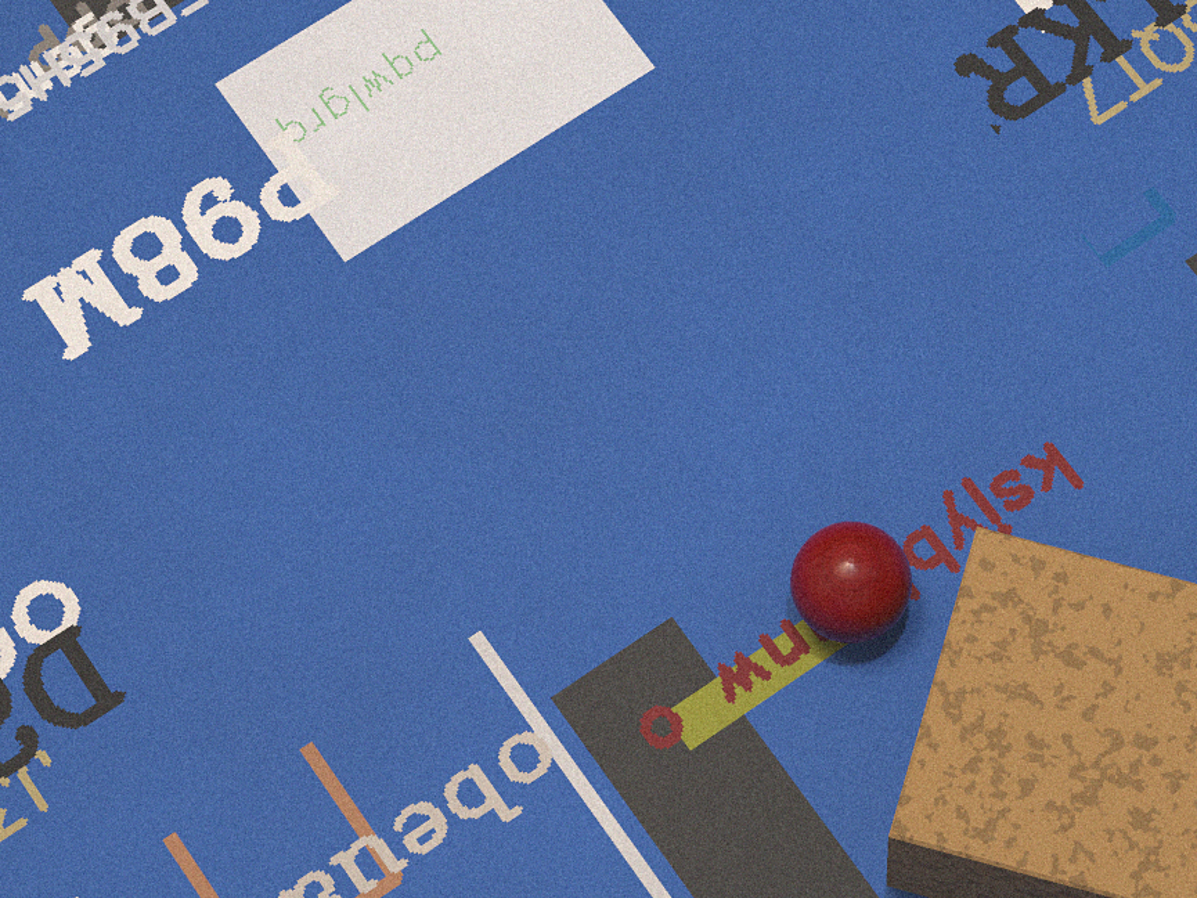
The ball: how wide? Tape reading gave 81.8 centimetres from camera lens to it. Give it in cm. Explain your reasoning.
Distance from the camera ≈ 81.8 cm (as stated)
Opposite edges: (790, 582), (911, 582)
Apparent span = 911 - 790 = 121 px
Focal length ≈ 3060 px
Physical span = distance from the camera · apparent span / focal length = 81.8 · 121 / 3060 = 3.2 cm
